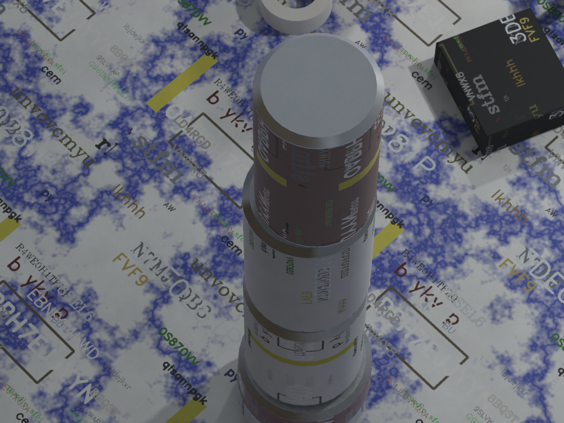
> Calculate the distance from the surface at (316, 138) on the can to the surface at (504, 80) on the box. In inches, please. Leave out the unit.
18.8
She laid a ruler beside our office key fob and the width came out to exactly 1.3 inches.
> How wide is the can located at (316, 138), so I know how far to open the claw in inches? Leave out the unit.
2.5
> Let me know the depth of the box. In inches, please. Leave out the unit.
61.2
